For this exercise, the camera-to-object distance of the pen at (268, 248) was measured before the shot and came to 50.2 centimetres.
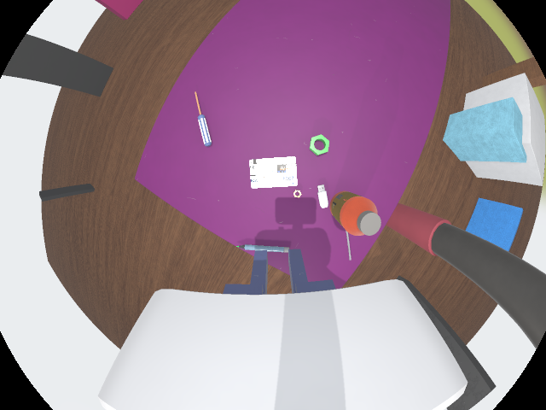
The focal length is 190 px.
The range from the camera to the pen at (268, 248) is 50.2 centimetres.
